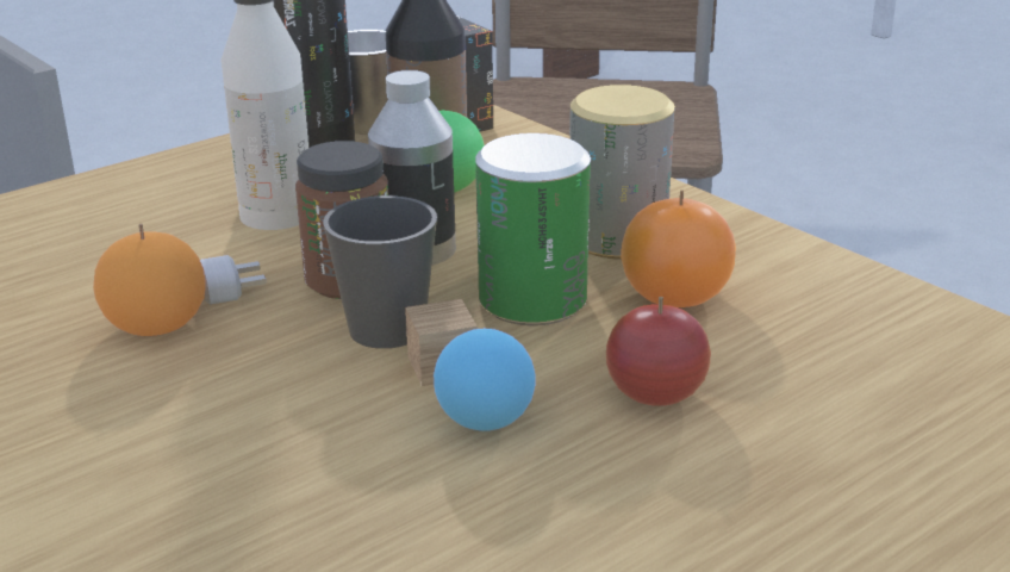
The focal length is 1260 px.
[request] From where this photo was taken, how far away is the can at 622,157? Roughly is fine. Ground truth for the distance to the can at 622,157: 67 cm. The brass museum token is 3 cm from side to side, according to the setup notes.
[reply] 67 cm
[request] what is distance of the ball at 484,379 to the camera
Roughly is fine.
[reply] Approximately 53 cm
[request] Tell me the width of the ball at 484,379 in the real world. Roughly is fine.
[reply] Approximately 4 cm
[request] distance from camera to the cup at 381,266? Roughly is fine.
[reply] Approximately 59 cm
